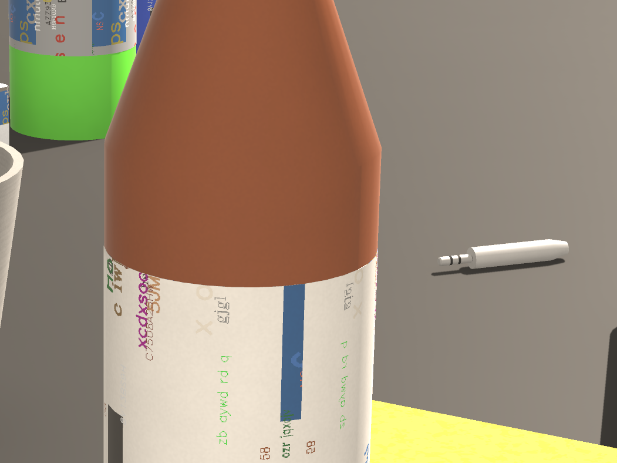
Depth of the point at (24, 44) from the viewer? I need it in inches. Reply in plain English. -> I'd say 39 inches.
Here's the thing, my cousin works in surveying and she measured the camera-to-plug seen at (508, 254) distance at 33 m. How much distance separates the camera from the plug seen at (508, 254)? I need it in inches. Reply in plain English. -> I think there's been a mix-up: it looks like 33 inches, not 33 m.
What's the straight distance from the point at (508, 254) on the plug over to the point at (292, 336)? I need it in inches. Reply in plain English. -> Just about 16 inches.
